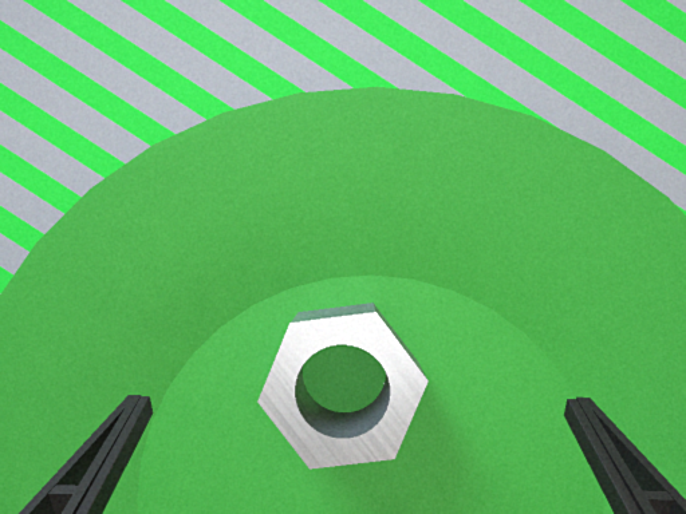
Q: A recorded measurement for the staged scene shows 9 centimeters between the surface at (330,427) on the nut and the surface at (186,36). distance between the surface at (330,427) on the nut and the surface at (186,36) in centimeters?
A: 9
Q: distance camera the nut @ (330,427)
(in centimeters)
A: 10.8
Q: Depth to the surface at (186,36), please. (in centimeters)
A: 11.9
